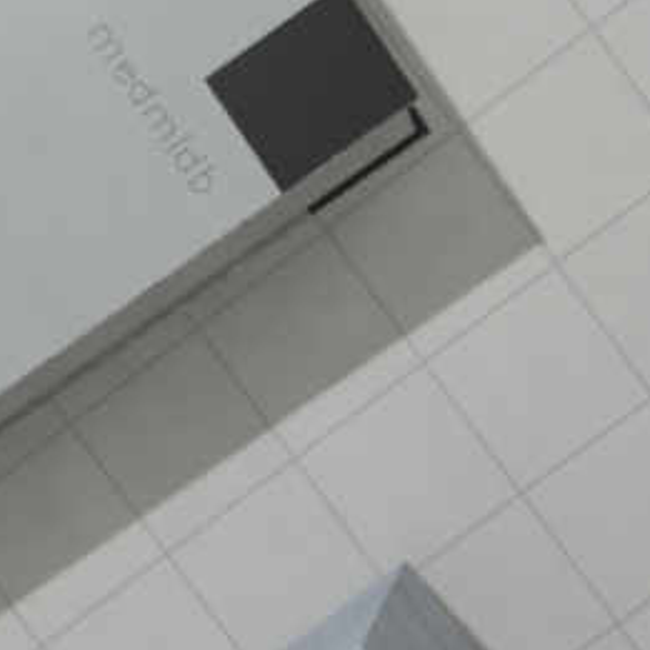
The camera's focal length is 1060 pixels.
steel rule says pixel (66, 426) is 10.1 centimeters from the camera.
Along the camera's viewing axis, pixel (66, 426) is 10.1 centimeters out.
